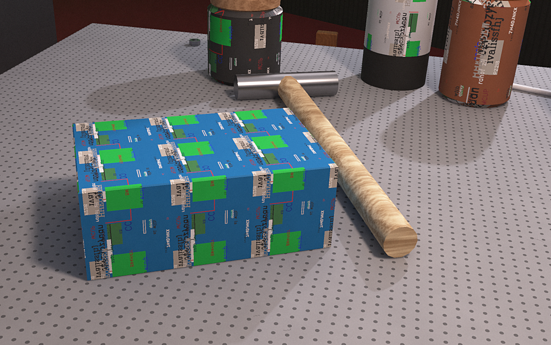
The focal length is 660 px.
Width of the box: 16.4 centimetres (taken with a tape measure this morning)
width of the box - 16.4 centimetres
